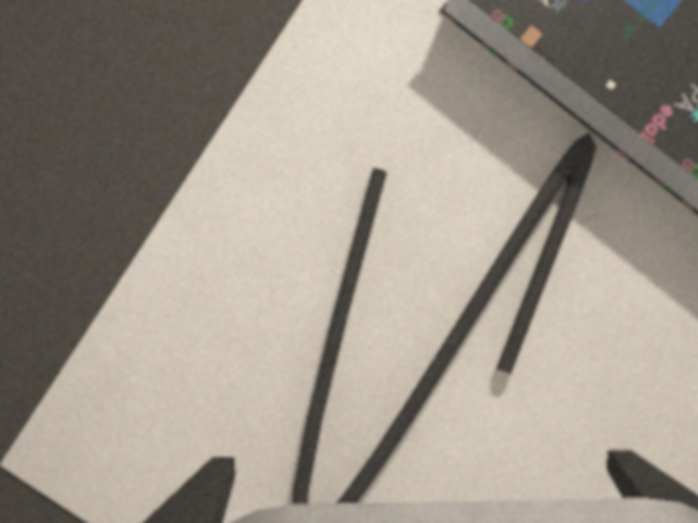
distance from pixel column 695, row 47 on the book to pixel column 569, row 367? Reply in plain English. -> Around 5 in.
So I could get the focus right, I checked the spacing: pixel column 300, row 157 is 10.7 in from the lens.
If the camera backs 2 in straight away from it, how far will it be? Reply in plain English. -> That would be 12.7 in.
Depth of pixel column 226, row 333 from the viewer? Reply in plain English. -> It's 10.4 in away.
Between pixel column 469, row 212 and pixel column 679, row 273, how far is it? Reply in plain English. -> It comes to 3.3 in.
